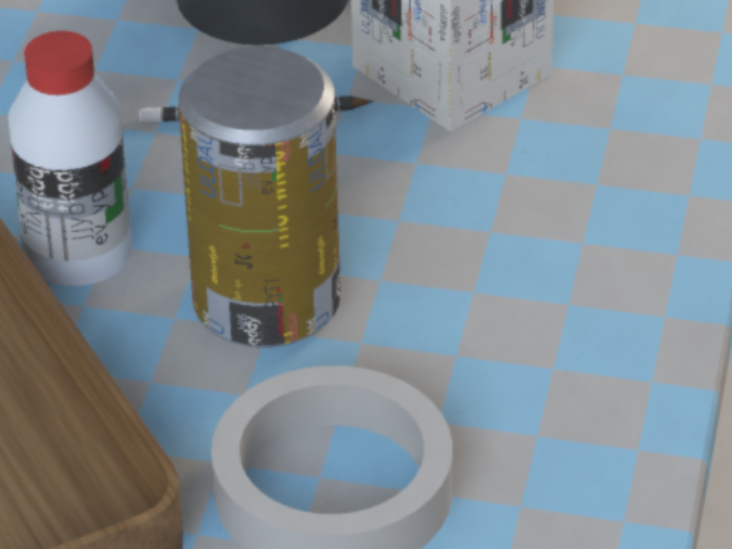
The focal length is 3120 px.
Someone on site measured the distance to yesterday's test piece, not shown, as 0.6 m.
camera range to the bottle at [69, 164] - 1.4 m
